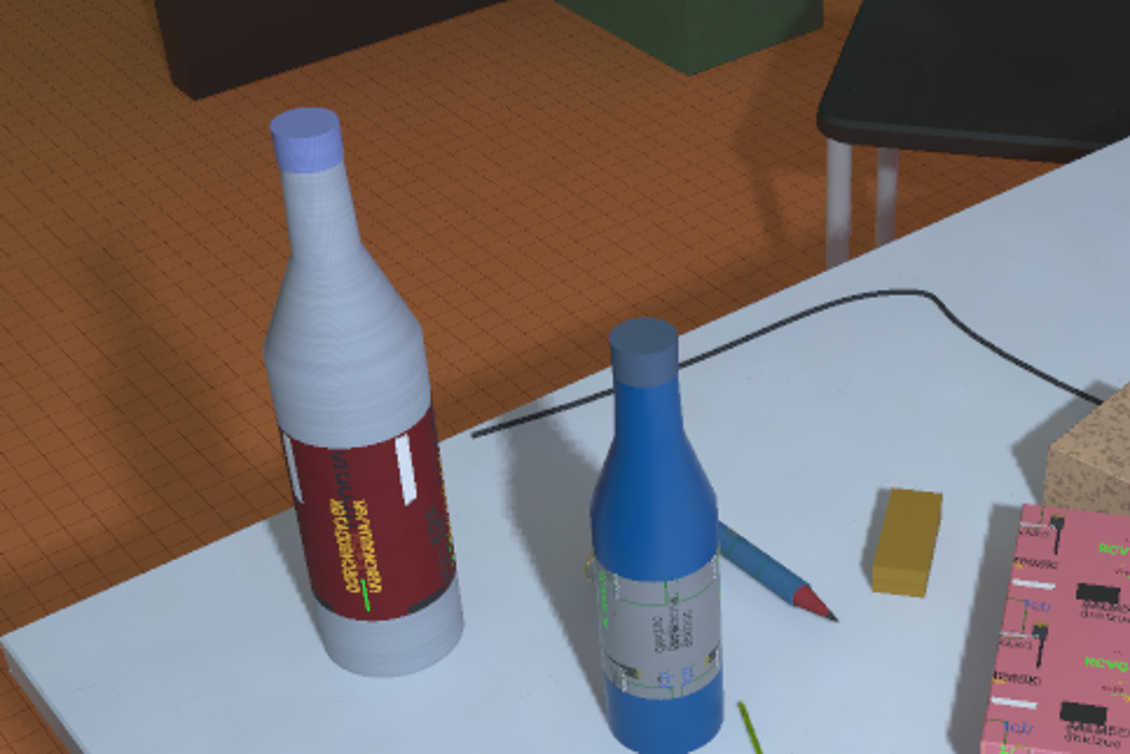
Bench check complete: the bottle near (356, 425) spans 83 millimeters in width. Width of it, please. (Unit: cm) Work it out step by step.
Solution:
Physical size = 8.3 cm (given)
So the width is 8.3 cm.
